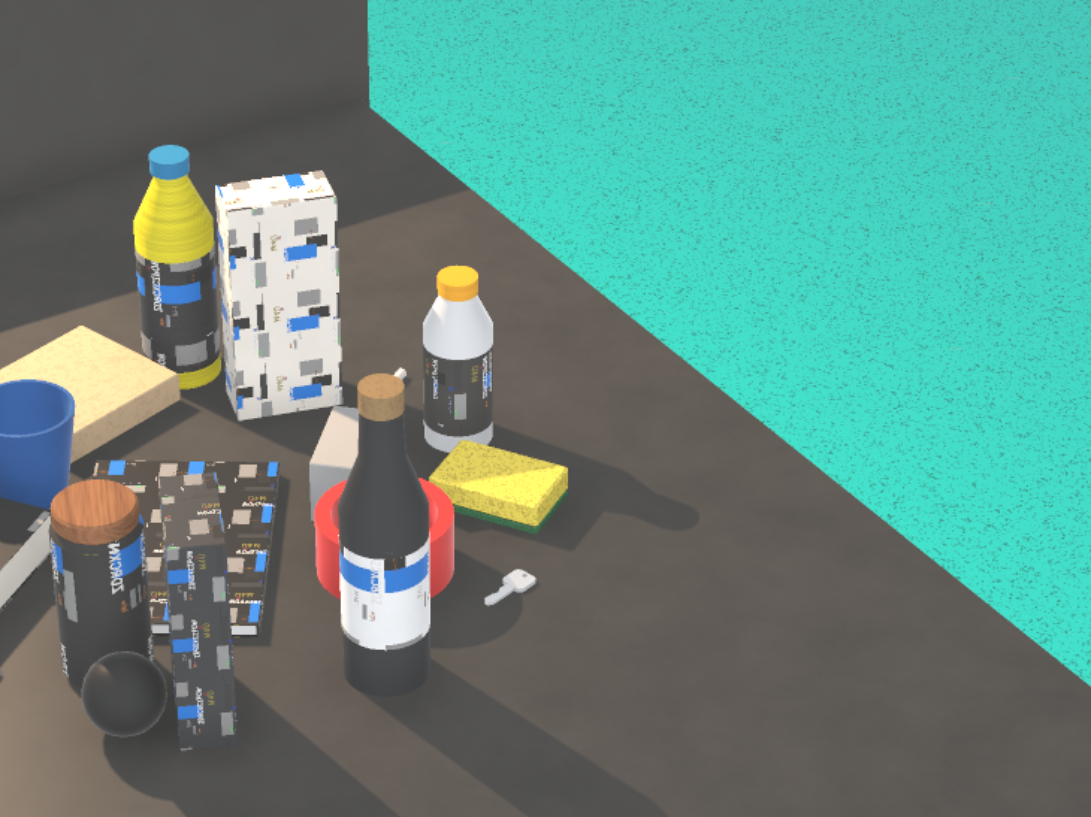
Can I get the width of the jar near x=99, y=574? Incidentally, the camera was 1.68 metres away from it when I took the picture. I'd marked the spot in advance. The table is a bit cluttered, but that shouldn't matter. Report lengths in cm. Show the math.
Depth = 168.0 cm (given)
Opposite edges: (54, 586), (147, 577)
Size in the image = √((147 - 54)² + (586 - 577)²) = 93 px
Focal length ≈ 3120 px
Physical size = depth × size in the image / focal length = 168.0 × 93 / 3120 = 5.0 cm
